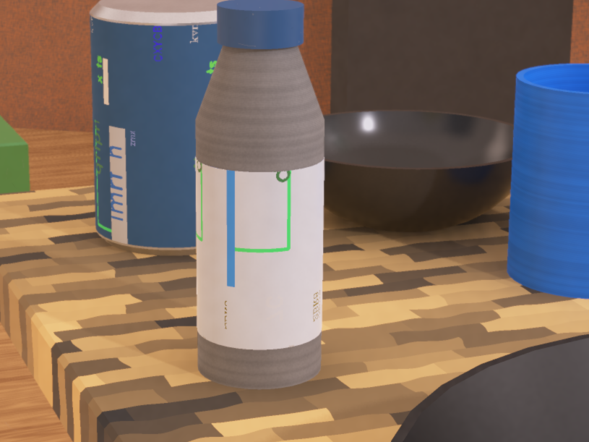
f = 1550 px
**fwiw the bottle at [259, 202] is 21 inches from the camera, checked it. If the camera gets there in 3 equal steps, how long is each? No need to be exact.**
That comes to 7 inches.

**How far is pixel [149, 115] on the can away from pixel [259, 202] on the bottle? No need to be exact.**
6 inches

